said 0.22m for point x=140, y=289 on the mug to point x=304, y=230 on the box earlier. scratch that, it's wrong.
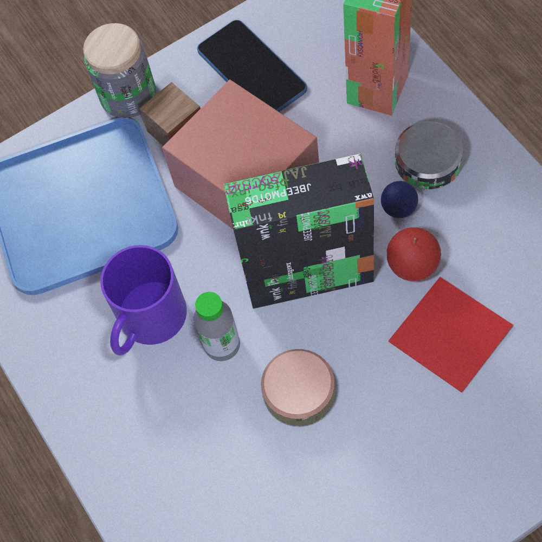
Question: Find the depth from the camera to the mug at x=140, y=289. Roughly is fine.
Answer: ~1.34m

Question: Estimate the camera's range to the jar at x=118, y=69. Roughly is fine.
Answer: ~1.37m

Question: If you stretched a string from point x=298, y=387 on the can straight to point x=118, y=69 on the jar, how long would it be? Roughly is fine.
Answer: ~0.47m

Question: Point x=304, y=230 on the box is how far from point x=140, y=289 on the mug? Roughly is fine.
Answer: ~0.27m

